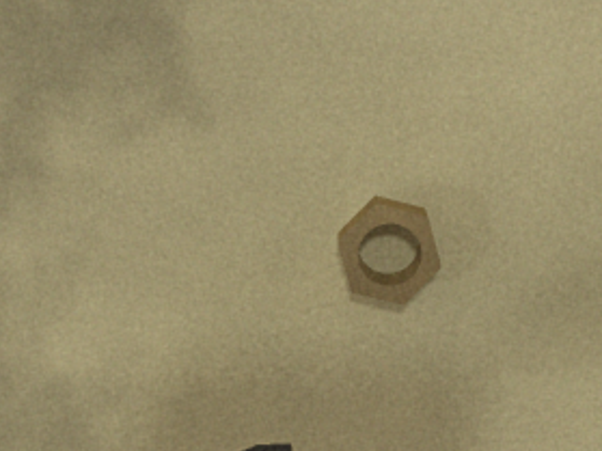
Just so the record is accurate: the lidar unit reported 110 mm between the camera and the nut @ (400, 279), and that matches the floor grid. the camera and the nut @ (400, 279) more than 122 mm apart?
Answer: No.
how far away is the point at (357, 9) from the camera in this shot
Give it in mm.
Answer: 108
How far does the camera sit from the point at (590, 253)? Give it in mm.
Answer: 112
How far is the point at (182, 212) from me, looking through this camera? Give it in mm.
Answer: 114
